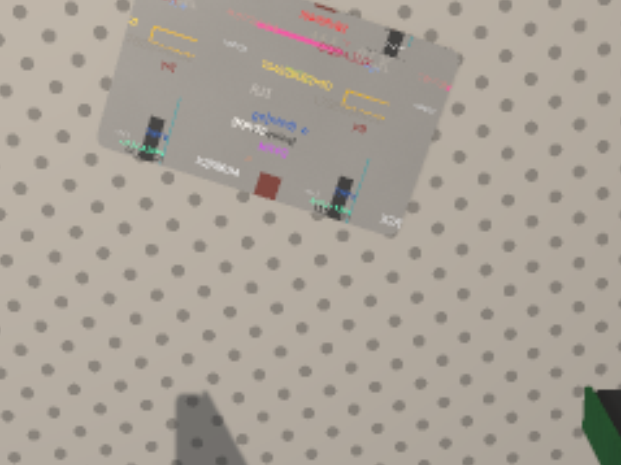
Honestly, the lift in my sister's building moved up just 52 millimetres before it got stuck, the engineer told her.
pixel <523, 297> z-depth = 328 millimetres
